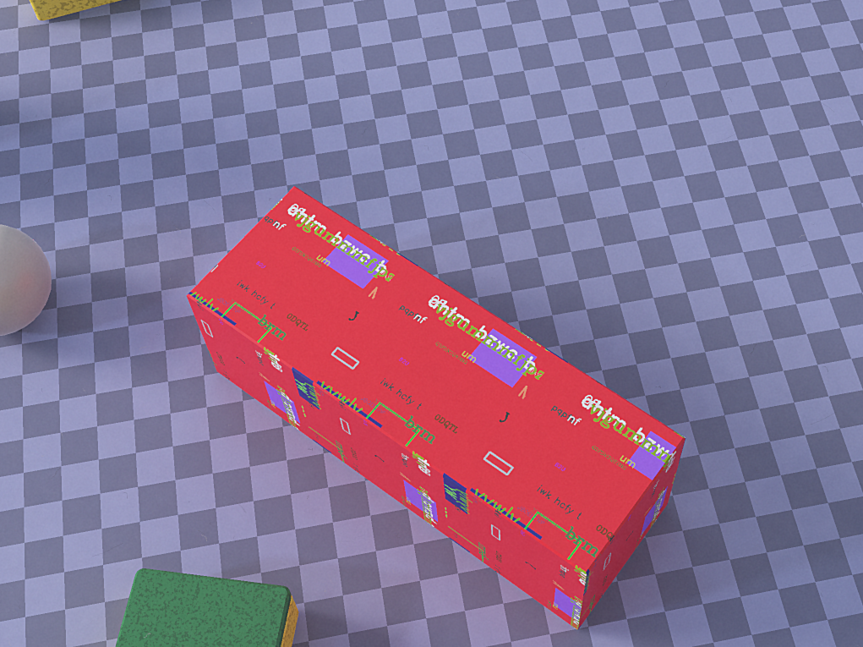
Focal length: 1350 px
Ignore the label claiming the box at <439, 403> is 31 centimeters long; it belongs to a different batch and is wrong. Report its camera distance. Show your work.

True span ~ 19.8 cm
Edges: (233, 249), (640, 540)
Apparent span = sqrt((640 - 233)**2 + (540 - 249)**2) = 500 px
Depth = focal length * true span / apparent span = 1350 * 19.8 / 500 = 53.5 cm
